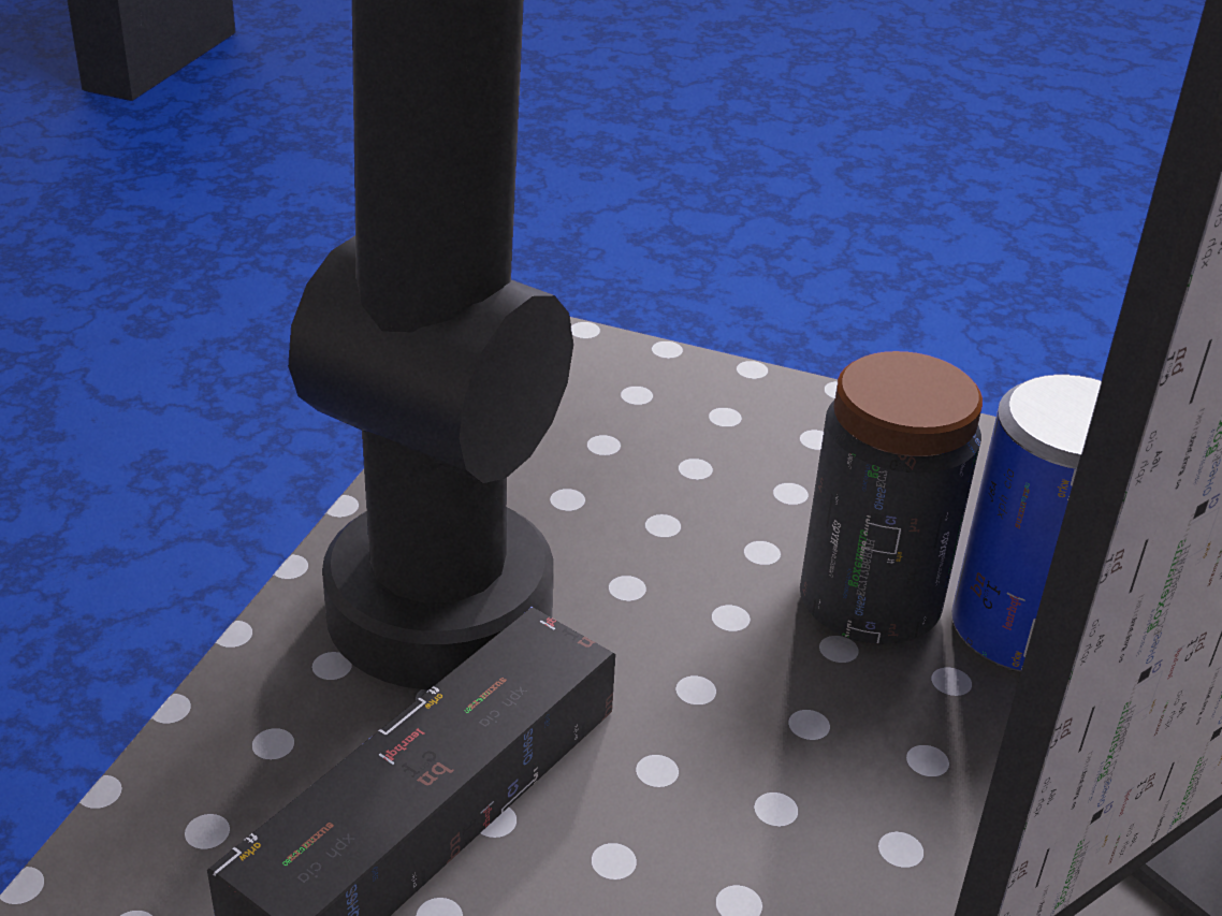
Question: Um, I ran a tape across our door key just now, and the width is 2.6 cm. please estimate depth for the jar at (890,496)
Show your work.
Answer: Real size ≈ 6.4 cm
Edges: (815, 485), (964, 510)
Apparent size = √((964 - 815)² + (510 - 485)²) = 151 px
Focal length ≈ 1590 px
Depth = focal length · real size / apparent size = 1590 · 6.4 / 151 = 67.4 cm
